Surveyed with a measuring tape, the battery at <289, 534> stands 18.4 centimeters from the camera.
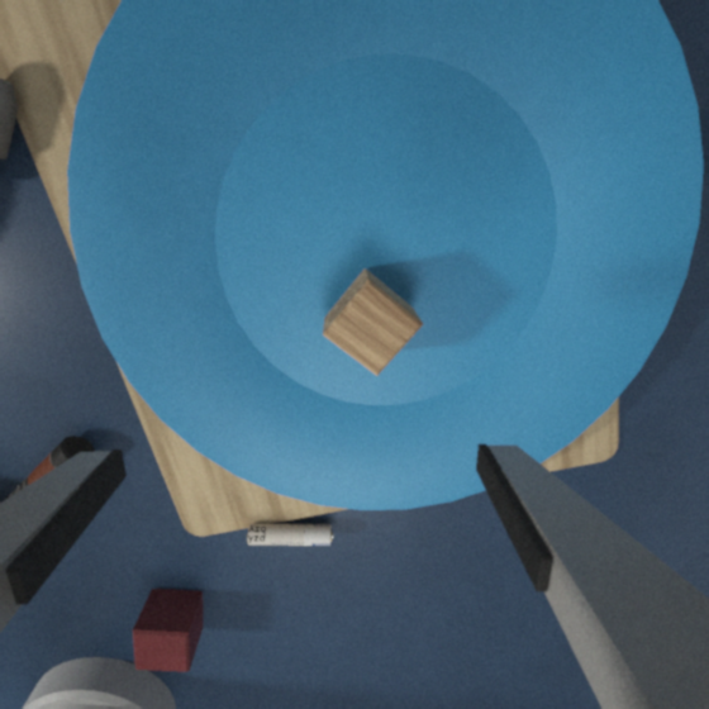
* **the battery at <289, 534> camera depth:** 18.4 centimeters
